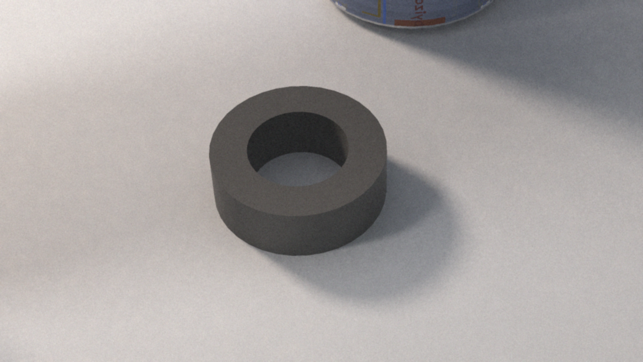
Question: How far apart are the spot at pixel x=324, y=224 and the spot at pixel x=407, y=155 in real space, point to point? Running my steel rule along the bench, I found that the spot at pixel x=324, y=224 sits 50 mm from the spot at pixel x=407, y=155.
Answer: 50 mm

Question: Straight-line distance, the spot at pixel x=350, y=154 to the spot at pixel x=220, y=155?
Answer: 40 mm

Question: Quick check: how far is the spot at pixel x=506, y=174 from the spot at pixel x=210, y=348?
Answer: 114 mm

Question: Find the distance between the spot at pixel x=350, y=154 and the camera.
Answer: 404 mm

